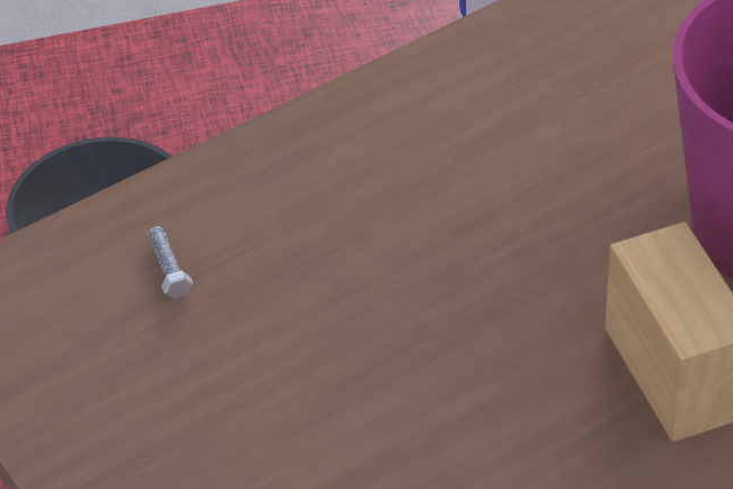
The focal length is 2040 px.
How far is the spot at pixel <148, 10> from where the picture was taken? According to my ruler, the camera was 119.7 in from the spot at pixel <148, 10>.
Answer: 119.7 in
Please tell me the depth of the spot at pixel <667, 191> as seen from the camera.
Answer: 39.8 in
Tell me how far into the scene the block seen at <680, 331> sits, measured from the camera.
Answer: 34.4 in
